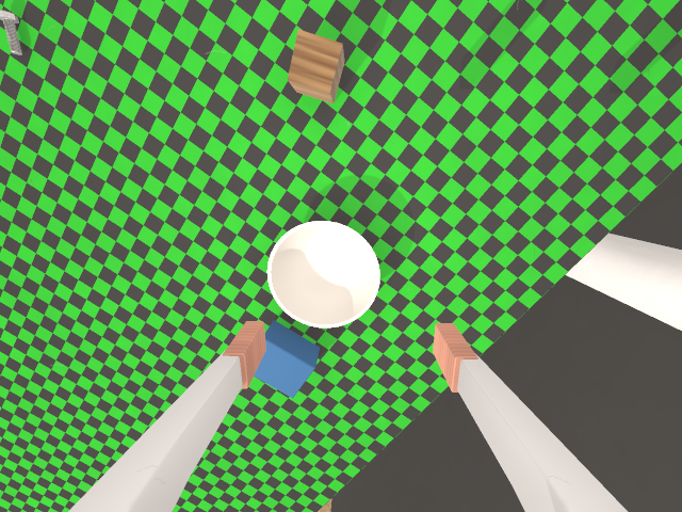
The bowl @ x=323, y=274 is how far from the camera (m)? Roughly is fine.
Looks like 0.24 m.
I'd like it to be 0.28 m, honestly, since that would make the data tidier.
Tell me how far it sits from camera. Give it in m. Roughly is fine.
It's 0.24 m away.
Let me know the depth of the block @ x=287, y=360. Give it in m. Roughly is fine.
About 0.24 m.
